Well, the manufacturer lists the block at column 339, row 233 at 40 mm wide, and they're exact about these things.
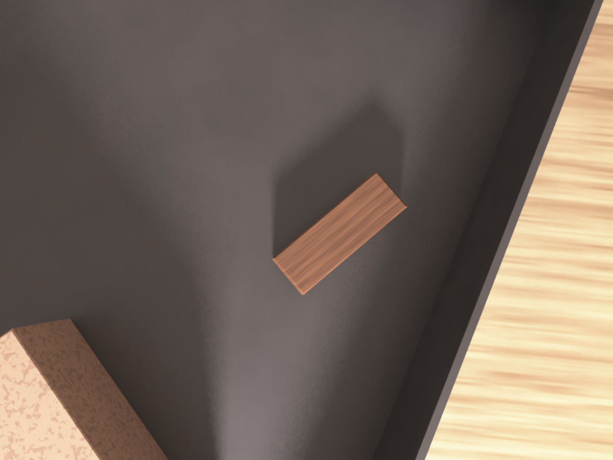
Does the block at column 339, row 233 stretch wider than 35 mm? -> Yep.
